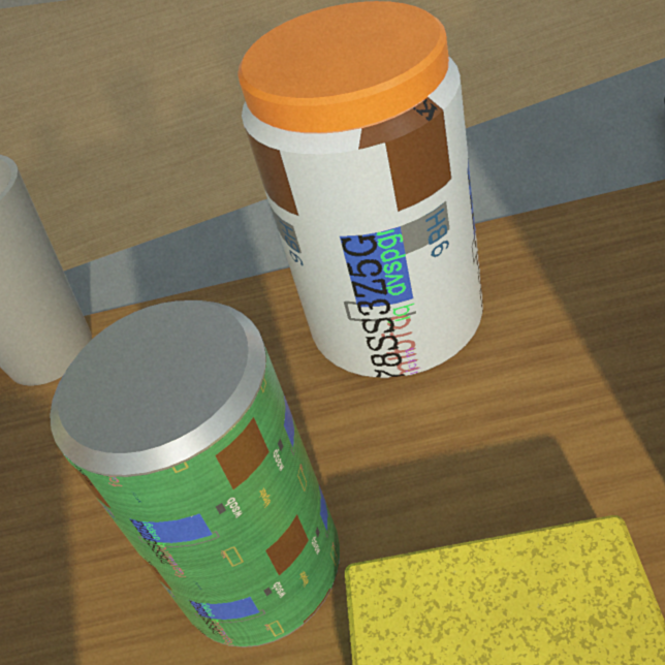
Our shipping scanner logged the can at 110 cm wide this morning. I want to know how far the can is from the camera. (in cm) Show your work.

110 cm can't be right, so I'll go by the picture.
True size ≈ 6.2 cm
Opposite edges: (125, 535), (290, 412)
Apparent size = √((290 − 125)² + (535 − 412)²) = 206 px
Focal length ≈ 750 px
Distance = focal length × true size / apparent size = 750 × 6.2 / 206 = 22.6 cm
